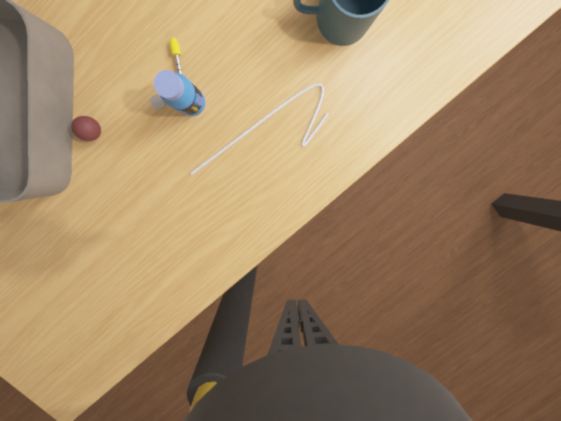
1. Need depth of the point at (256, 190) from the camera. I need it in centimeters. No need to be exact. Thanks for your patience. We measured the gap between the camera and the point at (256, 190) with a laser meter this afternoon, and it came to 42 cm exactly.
42 cm.
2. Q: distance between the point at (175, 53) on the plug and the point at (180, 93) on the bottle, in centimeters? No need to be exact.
Approximately 11 cm.
